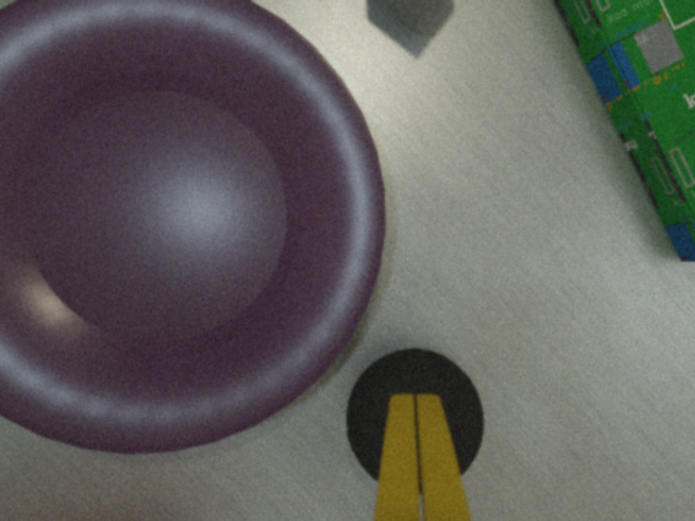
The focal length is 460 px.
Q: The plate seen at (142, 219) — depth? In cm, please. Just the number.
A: 16.1
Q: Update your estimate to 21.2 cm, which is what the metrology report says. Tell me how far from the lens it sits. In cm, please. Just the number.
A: 21.2
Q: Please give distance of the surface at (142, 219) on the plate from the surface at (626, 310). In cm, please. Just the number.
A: 23.1
